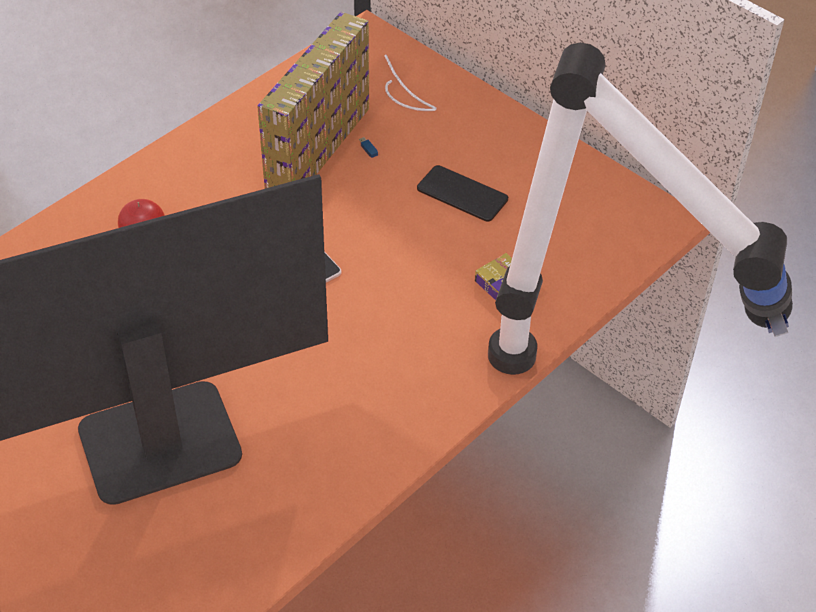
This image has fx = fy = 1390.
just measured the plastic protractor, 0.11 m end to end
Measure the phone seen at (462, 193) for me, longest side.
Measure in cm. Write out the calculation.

Depth ≈ 245.7 cm
Edges: (425, 176), (500, 209)
Apparent span = √((500 - 425)² + (209 - 176)²) = 82 px
Physical span = depth · apparent span / focal length = 245.7 · 82 / 1390 = 14.5 cm
